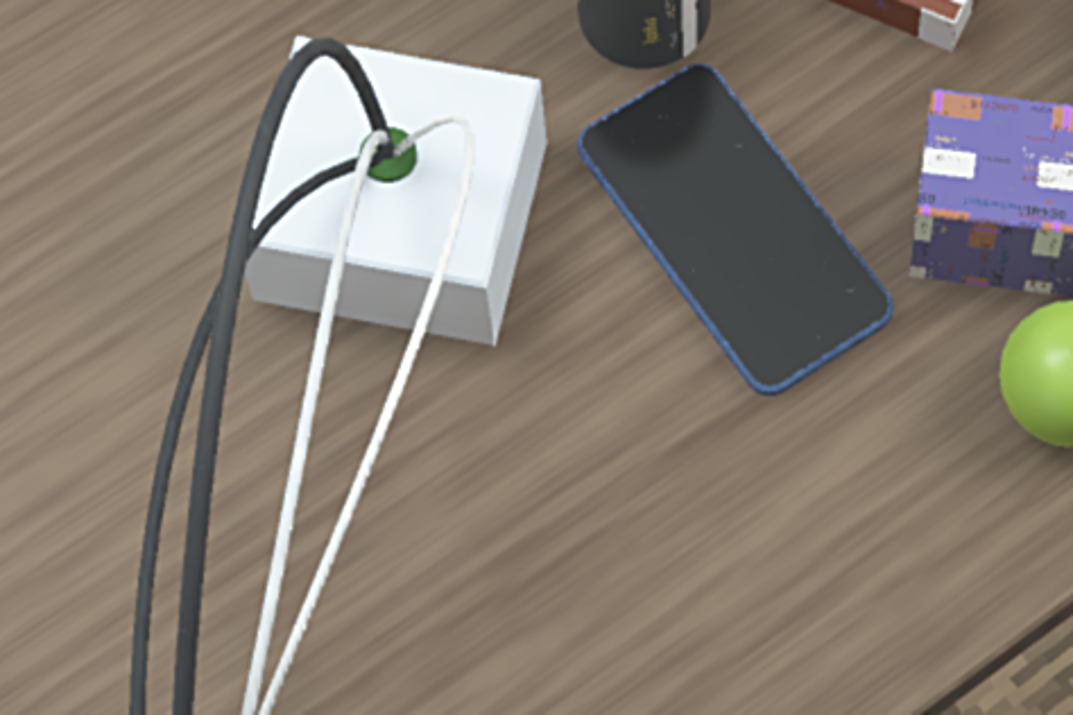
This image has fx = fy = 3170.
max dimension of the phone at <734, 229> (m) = 0.15
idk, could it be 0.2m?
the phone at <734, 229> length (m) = 0.15
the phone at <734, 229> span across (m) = 0.07
